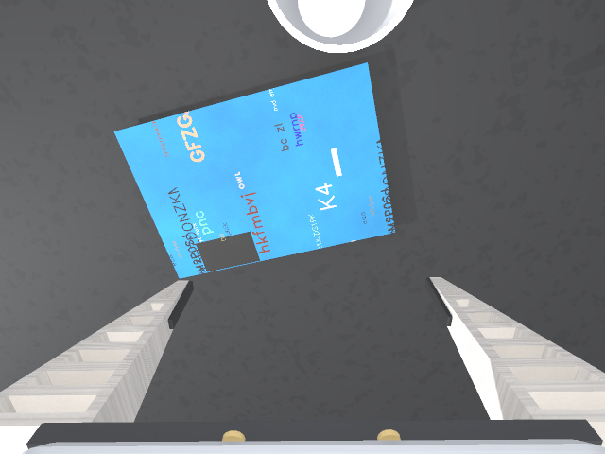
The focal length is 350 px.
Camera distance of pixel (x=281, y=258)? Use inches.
11.1 inches
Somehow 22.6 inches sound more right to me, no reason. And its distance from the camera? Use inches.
11.1 inches
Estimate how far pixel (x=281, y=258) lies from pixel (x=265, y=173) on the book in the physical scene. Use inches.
2.9 inches
